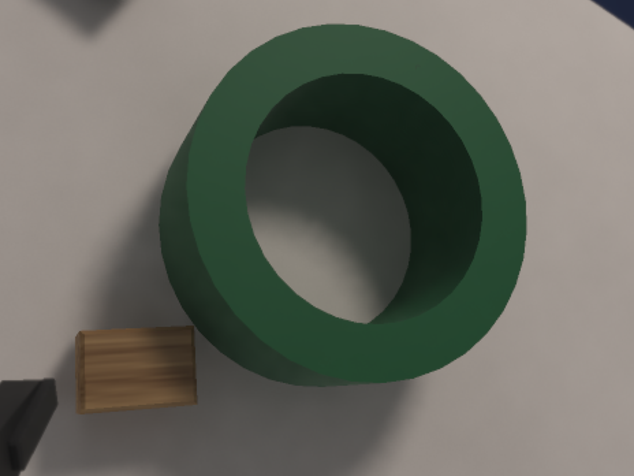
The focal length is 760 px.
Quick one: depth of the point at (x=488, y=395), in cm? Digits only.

27.9

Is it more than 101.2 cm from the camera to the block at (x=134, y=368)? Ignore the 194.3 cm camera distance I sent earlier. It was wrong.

no

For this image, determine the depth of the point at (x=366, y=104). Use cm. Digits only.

25.3

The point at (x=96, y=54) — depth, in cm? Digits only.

25.3

